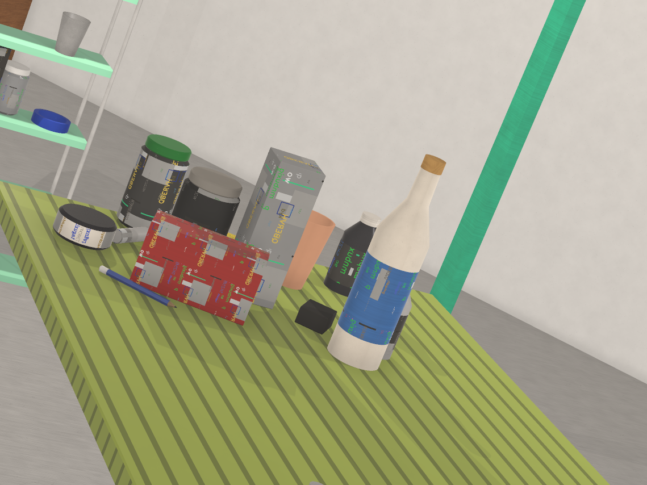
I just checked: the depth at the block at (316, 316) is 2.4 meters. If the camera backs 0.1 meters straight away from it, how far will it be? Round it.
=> 2.5 meters
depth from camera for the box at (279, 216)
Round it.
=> 2.4 meters
